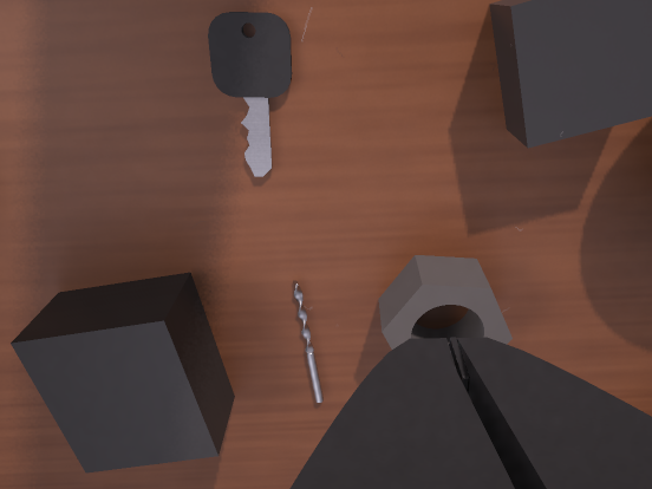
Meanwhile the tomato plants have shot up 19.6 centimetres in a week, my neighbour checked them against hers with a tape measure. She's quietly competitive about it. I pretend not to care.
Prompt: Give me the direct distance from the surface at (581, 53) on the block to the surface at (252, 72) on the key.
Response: About 9 centimetres

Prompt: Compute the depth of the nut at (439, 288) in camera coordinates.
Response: About 16.1 centimetres

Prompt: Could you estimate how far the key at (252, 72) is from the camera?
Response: About 15 centimetres

